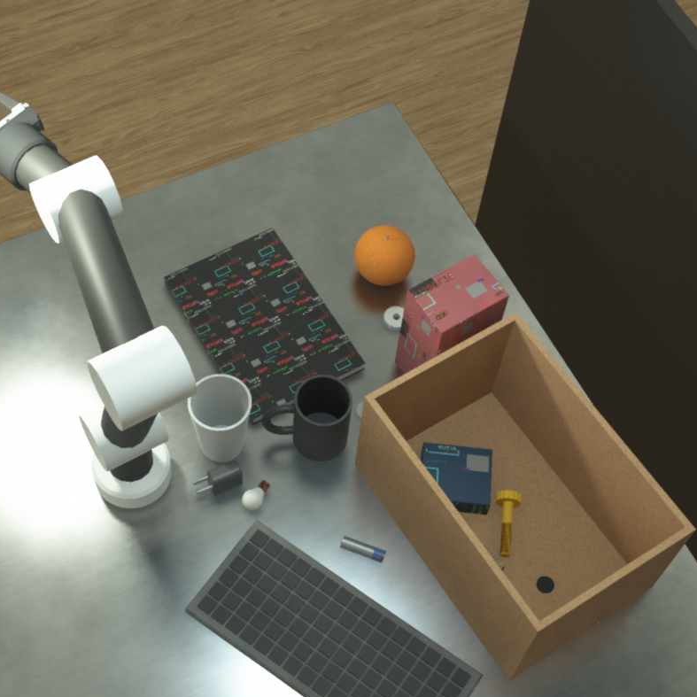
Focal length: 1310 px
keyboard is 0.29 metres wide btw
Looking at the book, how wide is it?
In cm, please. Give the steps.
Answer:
Depth ≈ 160.5 cm
Edges: (210, 357), (315, 291)
Size in pixels = √((315 − 210)² + (357 − 291)²) = 124 px
True size = depth × size in pixels ÷ focal length = 160.5 × 124 ÷ 1310 = 15.2 cm
